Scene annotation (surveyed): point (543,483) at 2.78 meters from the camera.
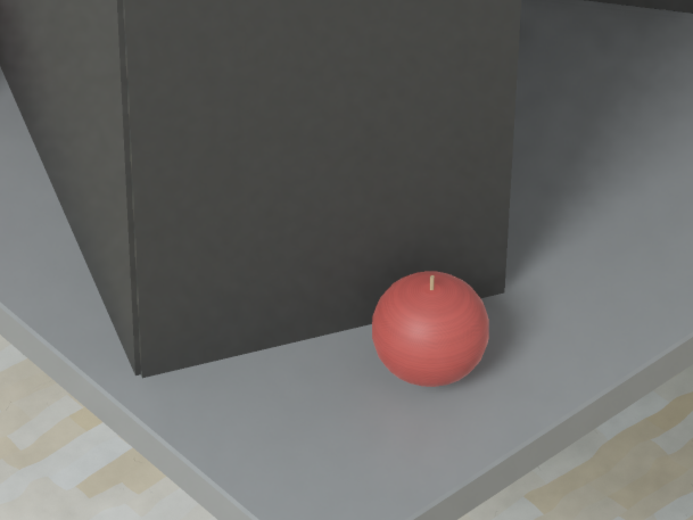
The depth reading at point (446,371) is 1.93 meters.
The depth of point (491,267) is 2.01 meters.
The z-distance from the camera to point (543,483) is 2.78 meters.
